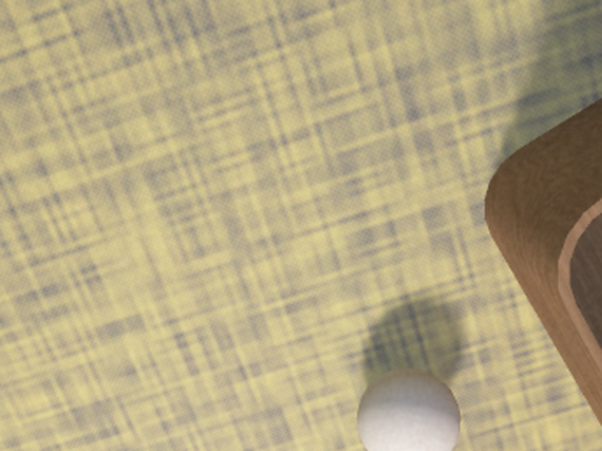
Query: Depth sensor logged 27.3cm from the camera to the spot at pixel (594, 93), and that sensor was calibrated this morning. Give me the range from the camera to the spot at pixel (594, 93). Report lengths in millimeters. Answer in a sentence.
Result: It's 273 millimetres, as stated.
